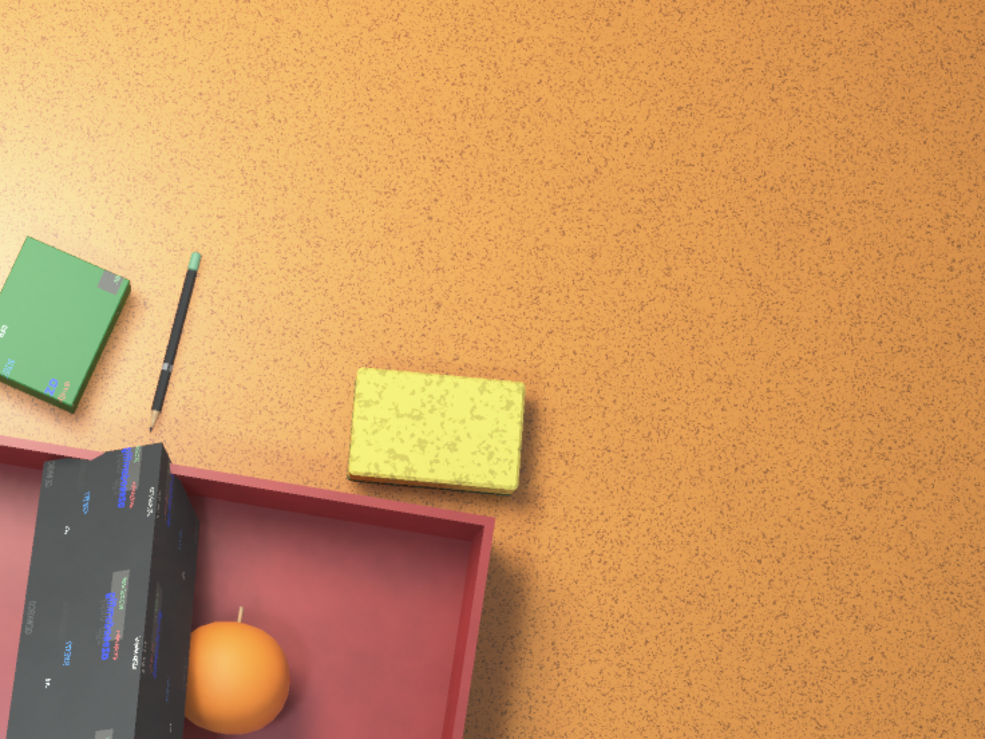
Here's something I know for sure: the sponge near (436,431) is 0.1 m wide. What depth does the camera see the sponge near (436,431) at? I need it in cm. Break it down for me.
Real size ≈ 10.0 cm, as given
Edge pixels: (431, 487), (441, 375)
Size in pixels = √((441 - 431)² + (487 - 375)²) = 112 px
Focal length ≈ 2430 px
Distance from the camera = focal length · real size / size in pixels = 2430 · 10.0 / 112 = 217.0 cm
